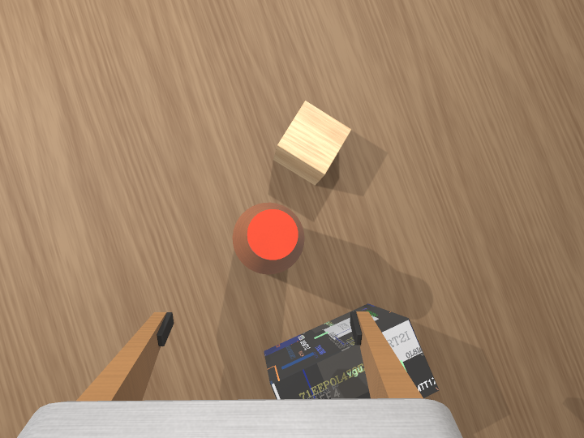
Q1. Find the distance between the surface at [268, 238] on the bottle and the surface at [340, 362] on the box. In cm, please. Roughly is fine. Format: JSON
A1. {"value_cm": 10}

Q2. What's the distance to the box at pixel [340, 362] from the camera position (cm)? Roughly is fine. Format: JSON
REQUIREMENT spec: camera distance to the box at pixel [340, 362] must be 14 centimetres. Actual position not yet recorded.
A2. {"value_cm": 25}

